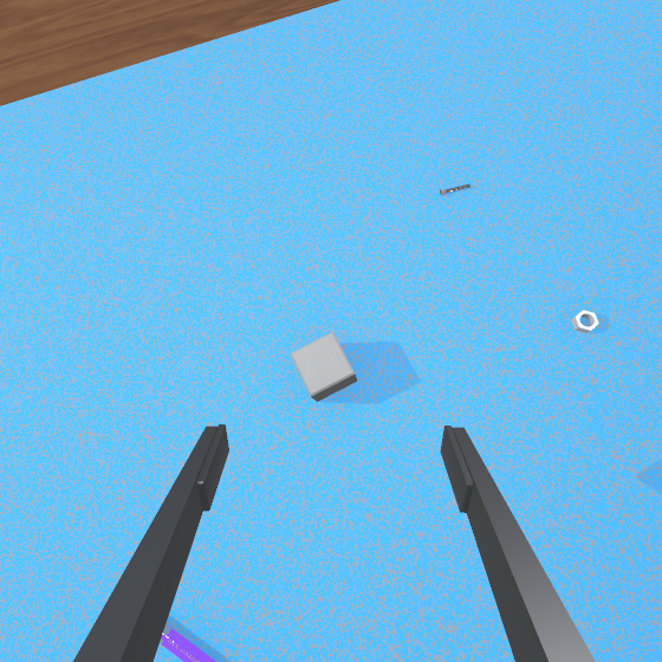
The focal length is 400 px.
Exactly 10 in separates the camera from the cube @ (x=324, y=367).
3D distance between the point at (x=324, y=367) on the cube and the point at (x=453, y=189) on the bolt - 6.8 in
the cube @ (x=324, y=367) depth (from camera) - 10 in
